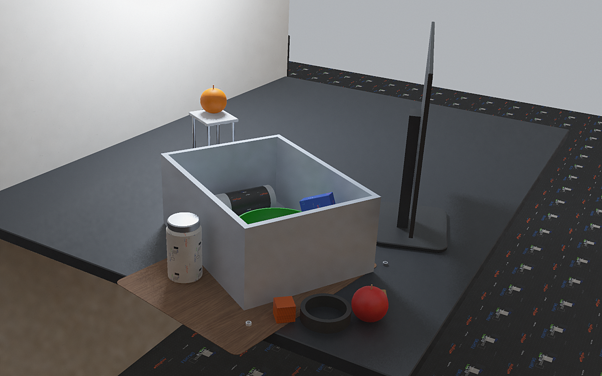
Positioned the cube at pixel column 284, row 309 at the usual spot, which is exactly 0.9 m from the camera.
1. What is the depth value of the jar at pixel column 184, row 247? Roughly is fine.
About 1 m
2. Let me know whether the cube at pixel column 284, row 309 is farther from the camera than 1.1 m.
No
